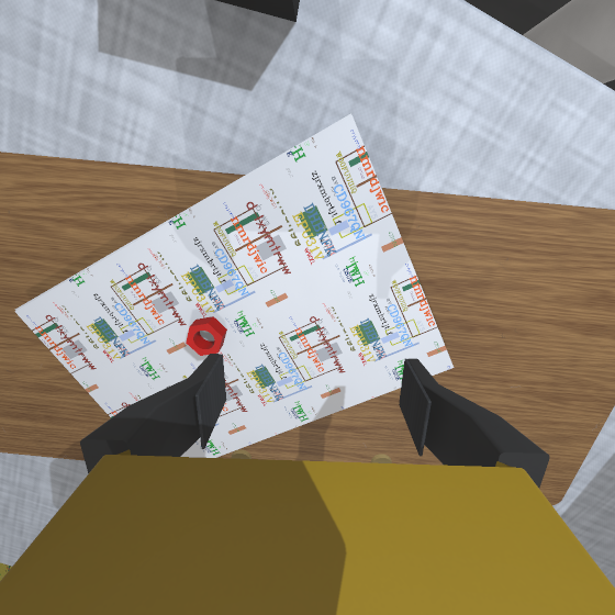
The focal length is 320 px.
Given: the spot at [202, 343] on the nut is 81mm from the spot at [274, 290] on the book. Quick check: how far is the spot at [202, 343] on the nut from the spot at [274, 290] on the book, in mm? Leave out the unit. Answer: 81
